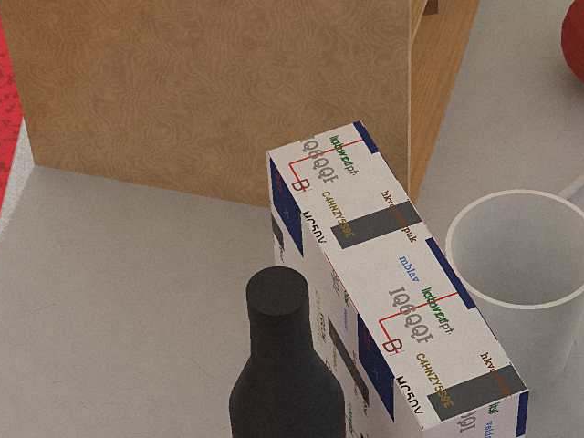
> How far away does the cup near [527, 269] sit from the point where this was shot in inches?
42.3 inches
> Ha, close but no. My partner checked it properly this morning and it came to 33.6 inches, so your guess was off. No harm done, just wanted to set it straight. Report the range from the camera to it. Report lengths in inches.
33.6 inches
